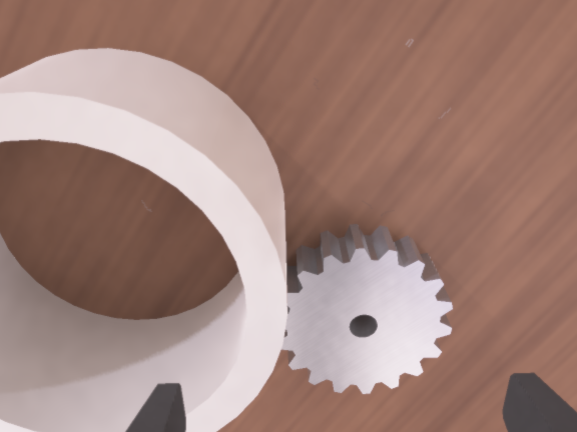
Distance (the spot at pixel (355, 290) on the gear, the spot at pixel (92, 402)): 0.076 meters
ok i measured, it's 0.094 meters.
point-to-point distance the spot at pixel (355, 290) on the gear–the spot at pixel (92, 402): 0.094 meters
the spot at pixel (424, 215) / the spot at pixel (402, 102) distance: 0.043 meters
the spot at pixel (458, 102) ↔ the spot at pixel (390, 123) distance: 0.023 meters
